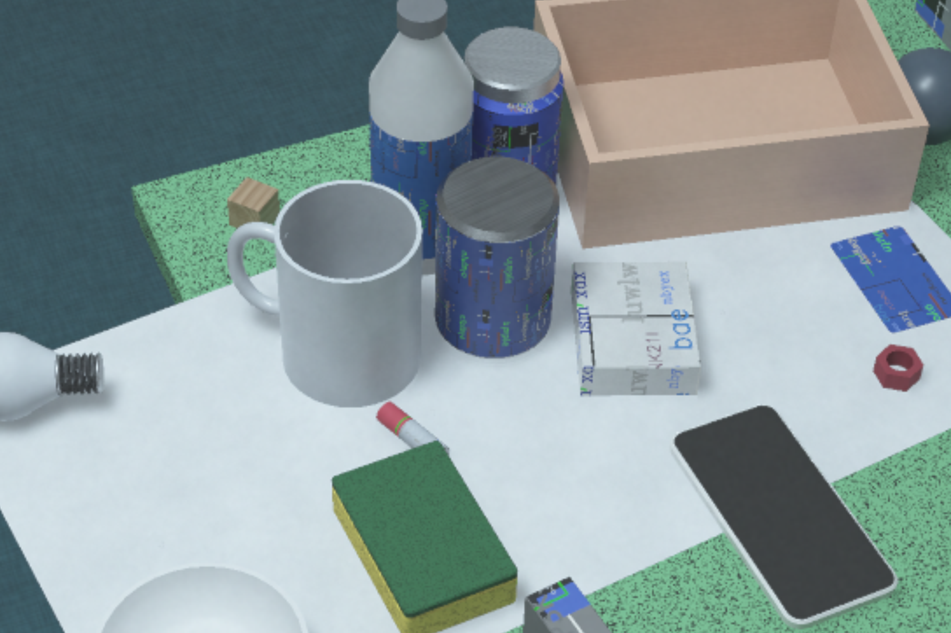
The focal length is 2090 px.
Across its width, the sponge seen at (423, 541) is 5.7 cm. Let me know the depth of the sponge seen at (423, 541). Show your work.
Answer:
Physical size = 5.7 cm (from the question)
Opposite edges: (366, 571), (479, 509)
Size in the image = √((479 − 366)² + (571 − 509)²) = 129 px
Distance = focal length × physical size ÷ size in the image = 2090 × 5.7 ÷ 129 = 92.3 cm
